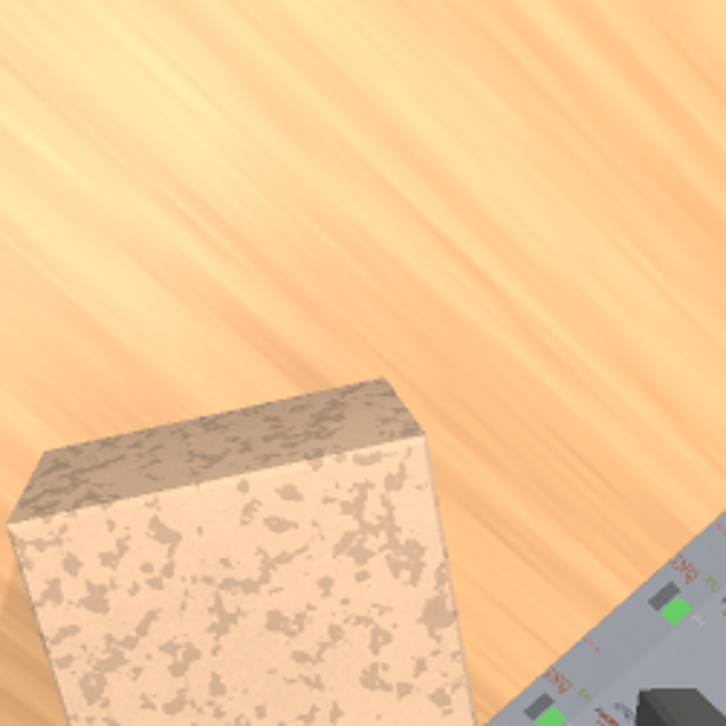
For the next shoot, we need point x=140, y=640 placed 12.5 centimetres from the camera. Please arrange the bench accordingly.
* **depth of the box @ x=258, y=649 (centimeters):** 11.8
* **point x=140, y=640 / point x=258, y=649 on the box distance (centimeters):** 1.6
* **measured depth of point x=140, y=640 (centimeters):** 11.4
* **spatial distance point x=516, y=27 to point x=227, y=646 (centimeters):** 9.9
